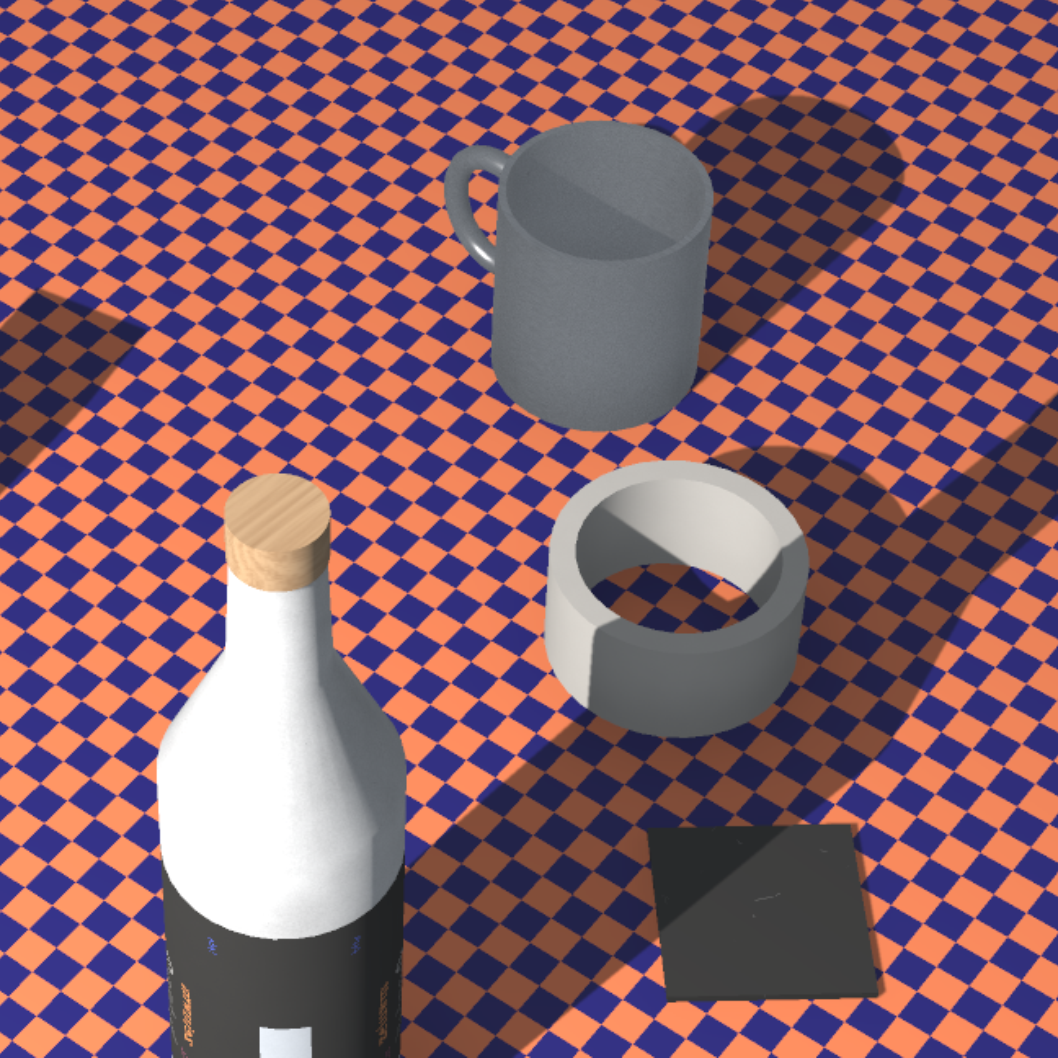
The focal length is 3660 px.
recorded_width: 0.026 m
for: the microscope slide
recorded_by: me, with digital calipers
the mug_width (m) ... 0.09
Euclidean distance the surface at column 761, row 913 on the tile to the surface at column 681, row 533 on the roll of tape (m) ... 0.17
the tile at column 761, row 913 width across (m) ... 0.07
